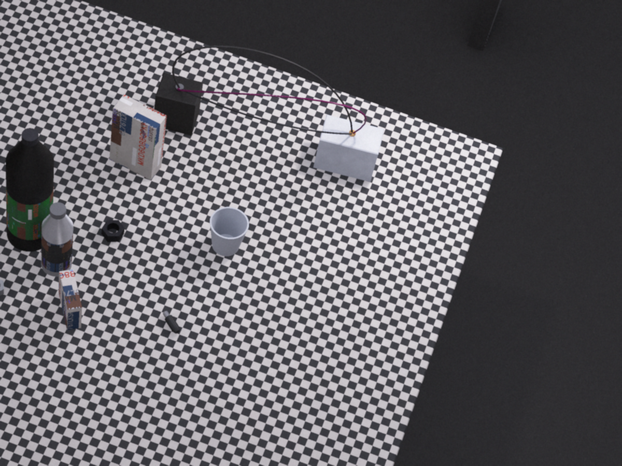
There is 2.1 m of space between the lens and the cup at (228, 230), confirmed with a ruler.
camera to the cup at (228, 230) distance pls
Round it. 2.1 m
